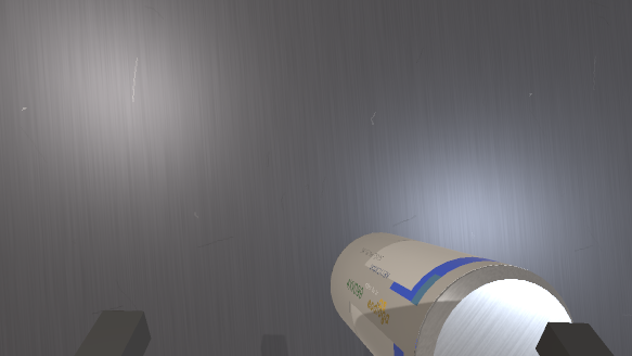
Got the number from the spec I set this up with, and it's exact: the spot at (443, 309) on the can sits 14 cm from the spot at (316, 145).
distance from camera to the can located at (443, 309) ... 12.6 cm
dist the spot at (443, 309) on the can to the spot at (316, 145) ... 14 cm
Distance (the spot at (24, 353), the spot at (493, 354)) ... 23.7 cm
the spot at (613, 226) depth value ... 29.1 cm
